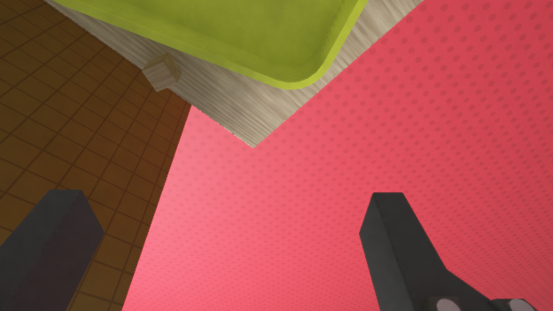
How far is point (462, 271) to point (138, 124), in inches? My estimate is 80.3in.
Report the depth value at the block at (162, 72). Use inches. The block at (162, 72) sits about 12.4in away.
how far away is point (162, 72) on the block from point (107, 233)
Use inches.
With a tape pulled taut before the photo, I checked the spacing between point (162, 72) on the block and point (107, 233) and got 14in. I get 14in.
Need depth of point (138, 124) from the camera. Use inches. 28.8in from the camera.
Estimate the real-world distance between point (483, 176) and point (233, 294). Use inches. I get 60in.
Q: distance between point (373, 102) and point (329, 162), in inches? I get 11.9in.
